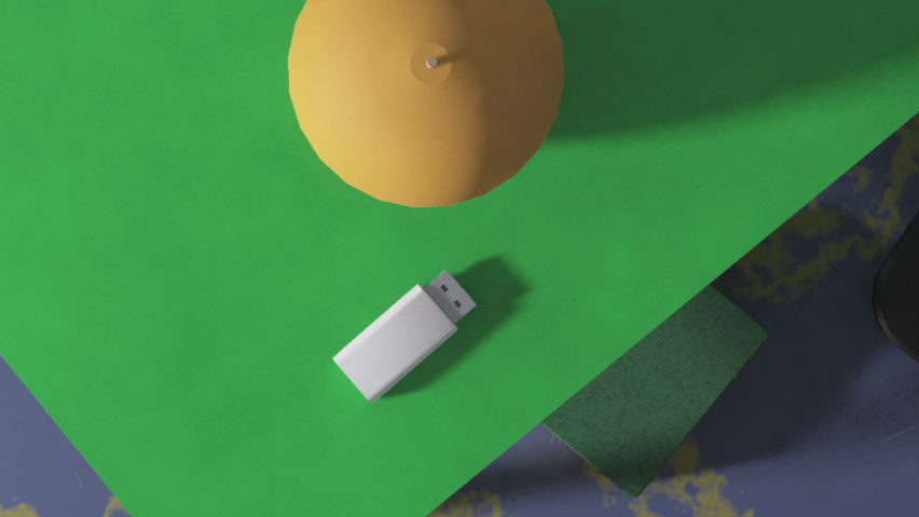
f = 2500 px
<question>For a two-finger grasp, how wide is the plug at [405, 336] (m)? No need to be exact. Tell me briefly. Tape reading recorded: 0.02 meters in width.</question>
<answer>I'll go with the given 0.02 meters.</answer>
